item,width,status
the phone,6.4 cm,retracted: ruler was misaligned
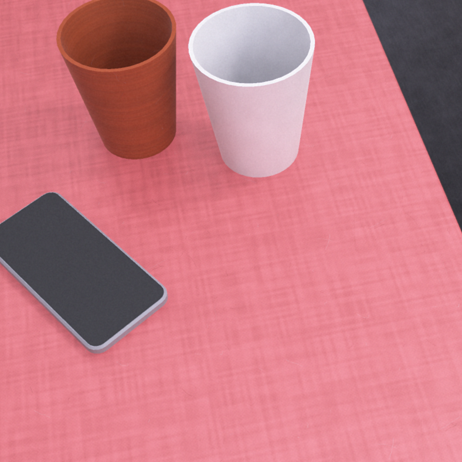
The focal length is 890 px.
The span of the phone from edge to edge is 7 cm.
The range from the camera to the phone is 64.5 cm.
